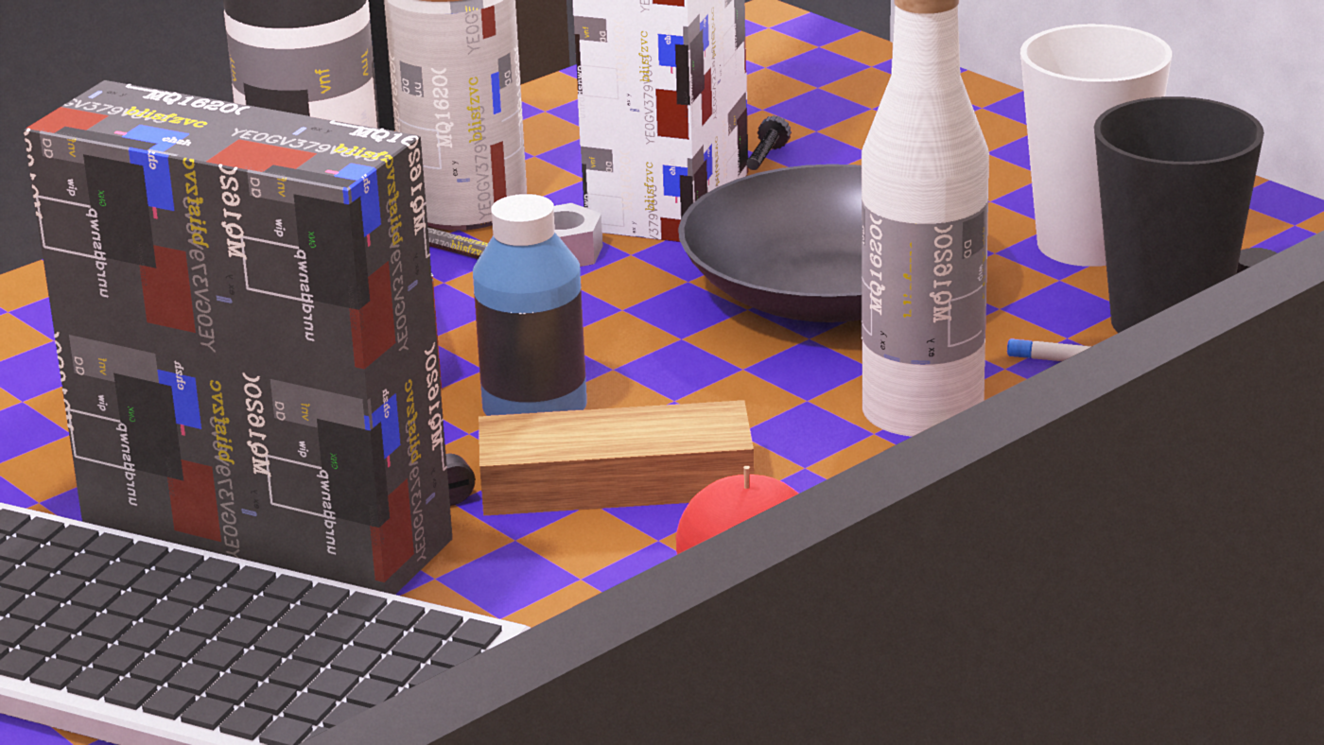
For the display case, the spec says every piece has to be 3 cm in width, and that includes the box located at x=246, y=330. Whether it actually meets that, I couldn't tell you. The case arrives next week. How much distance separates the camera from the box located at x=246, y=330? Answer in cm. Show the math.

Physical size ≈ 17.9 cm
Endpoints: (56, 352), (435, 322)
Size in pixels = sqrt((435 - 56)^2 + (352 - 322)^2) = 380 px
Focal length ≈ 2960 px
Distance = focal length * physical size / size in pixels = 2960 * 17.9 / 380 = 139.4 cm
